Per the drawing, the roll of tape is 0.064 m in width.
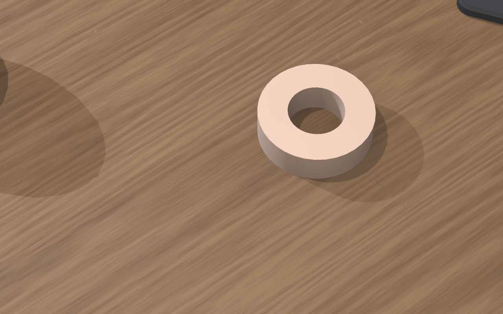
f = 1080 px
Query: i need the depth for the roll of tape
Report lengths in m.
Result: 0.581 m.
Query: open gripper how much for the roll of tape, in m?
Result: 0.064 m.
